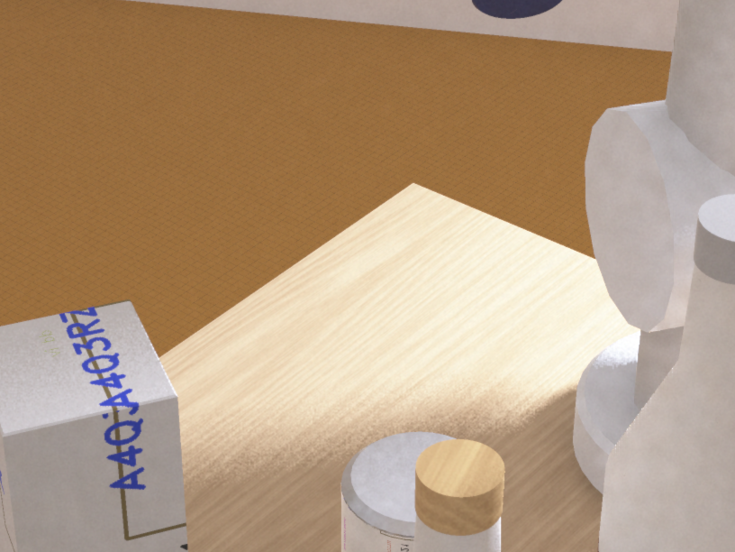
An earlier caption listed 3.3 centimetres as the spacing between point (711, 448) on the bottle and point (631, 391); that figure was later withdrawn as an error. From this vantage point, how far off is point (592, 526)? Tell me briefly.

98.7 centimetres from the camera.

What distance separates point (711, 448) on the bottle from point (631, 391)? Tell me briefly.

Close to 32.5 centimetres.

